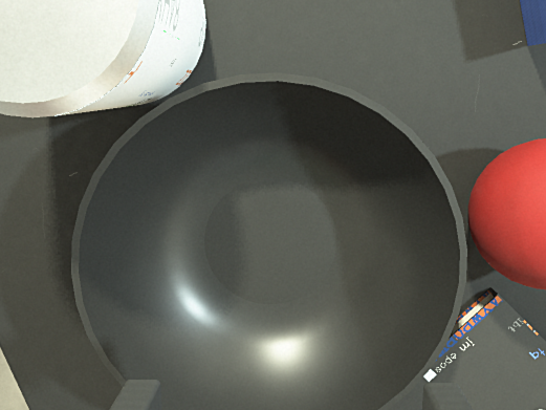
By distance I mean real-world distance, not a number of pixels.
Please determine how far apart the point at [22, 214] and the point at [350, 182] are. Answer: approximately 163 millimetres
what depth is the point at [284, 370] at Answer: approximately 256 millimetres
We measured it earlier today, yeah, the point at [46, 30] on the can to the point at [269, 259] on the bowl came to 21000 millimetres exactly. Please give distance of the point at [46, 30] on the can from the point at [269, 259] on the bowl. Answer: About 156 millimetres, going by the photo. Is 21000 millimetres a typo?
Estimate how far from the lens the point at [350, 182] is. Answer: approximately 246 millimetres
